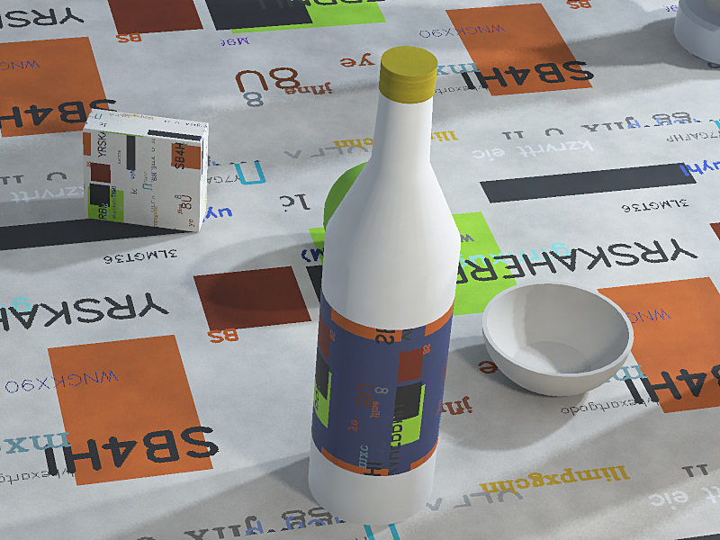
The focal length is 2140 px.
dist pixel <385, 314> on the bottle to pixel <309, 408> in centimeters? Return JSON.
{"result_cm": 19.4}
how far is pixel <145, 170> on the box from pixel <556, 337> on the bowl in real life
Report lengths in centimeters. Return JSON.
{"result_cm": 30.4}
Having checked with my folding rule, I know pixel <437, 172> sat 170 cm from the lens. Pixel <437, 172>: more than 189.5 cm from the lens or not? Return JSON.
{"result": false}
